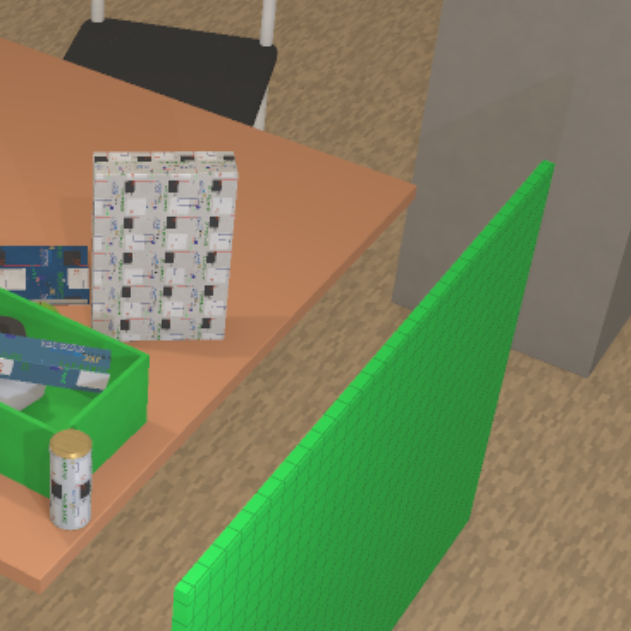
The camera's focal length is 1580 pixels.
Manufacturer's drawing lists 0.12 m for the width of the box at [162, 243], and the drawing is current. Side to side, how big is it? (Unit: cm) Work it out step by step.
Actual span ~ 12.0 cm (as stated)
There's nothing to calculate: the width is 12.0 cm.
